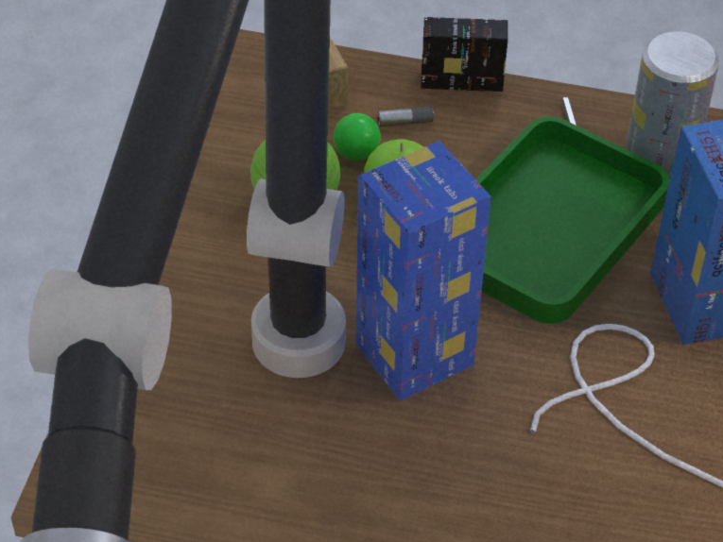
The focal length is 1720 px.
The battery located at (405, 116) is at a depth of 5.2 feet.
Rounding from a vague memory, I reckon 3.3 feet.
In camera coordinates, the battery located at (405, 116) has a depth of 5.2 feet.
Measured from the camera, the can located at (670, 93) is 4.9 feet away.
